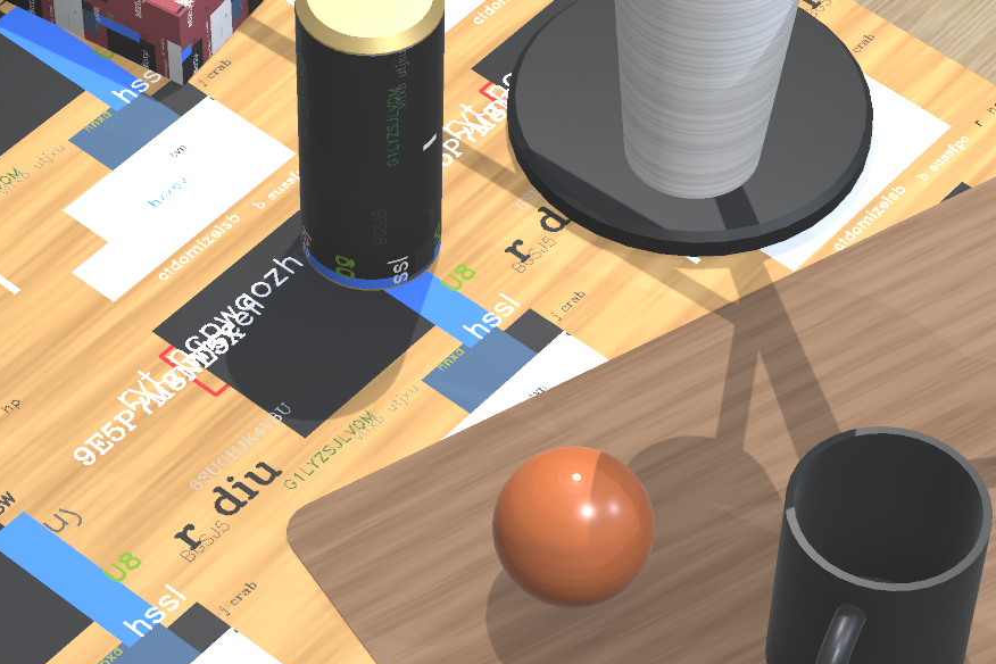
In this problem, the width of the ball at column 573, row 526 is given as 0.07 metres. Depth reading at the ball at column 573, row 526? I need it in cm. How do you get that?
Physical span = 7.0 cm (as stated)
Opposite edges: (512, 578), (635, 475)
Span in pixels = sqrt((635 - 512)**2 + (578 - 475)**2) = 160 px
Focal length ~ 3790 px
Distance from the camera = focal length * physical span / span in pixels = 3790 * 7.0 / 160 = 165.8 cm
